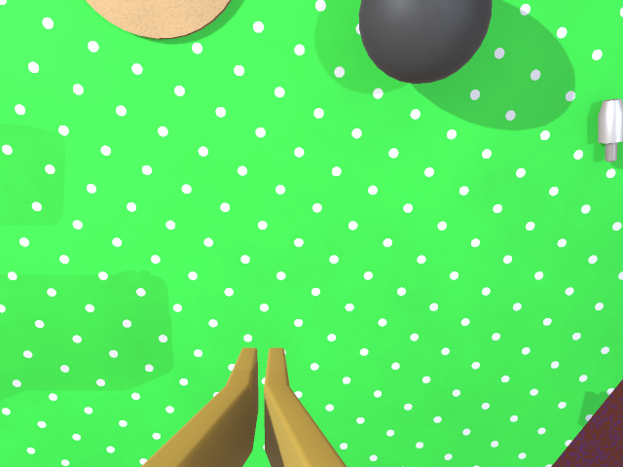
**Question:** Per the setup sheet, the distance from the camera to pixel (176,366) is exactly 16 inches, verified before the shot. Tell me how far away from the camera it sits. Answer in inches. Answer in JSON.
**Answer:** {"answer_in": 16}

